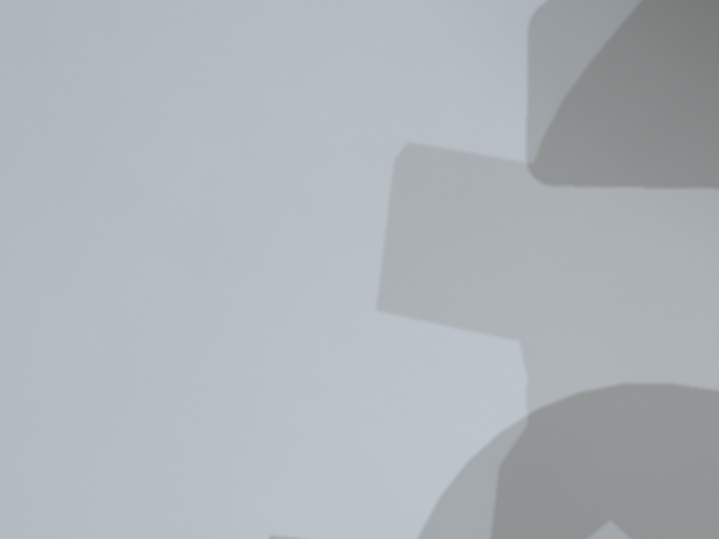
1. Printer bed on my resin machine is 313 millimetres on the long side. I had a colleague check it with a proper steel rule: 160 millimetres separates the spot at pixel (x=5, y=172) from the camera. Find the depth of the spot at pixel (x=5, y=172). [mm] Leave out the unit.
160
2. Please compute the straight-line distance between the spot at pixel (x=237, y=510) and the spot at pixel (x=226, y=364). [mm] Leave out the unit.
25
